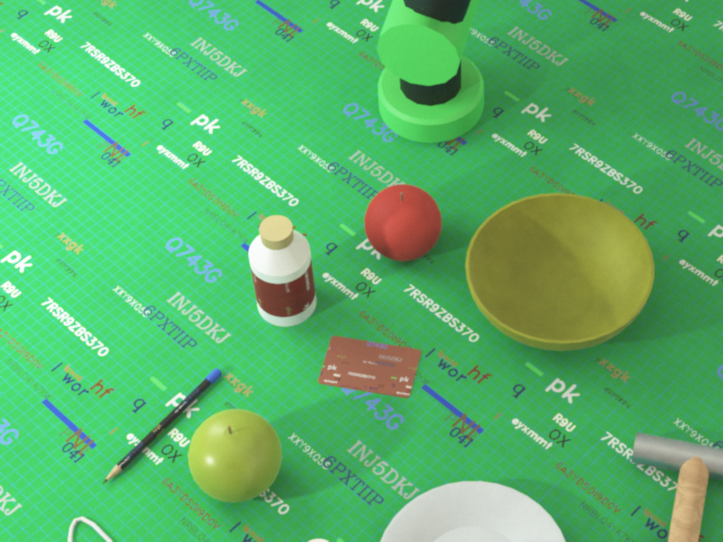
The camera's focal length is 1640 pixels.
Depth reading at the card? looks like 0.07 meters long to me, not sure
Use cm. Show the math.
Real size ≈ 8.5 cm
Opposite edges: (325, 359), (414, 374)
Size in pixels = √((414 − 325)² + (374 − 359)²) = 90 px
Distance = focal length × real size / size in pixels = 1640 × 8.5 / 90 = 154.9 cm
